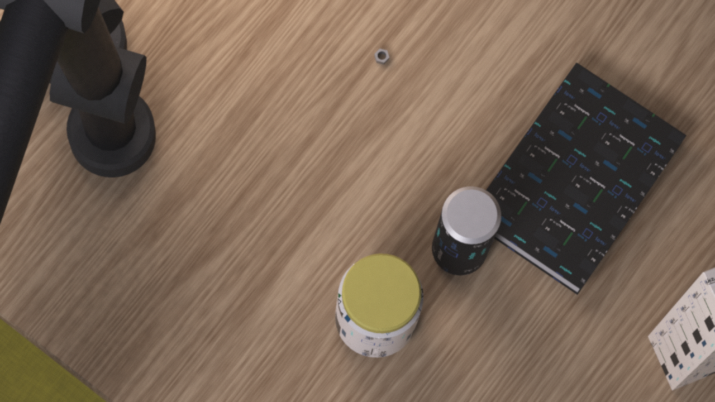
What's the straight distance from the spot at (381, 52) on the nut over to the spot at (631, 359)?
1.2 ft

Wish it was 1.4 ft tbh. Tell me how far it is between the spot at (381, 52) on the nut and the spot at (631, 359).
1.2 ft

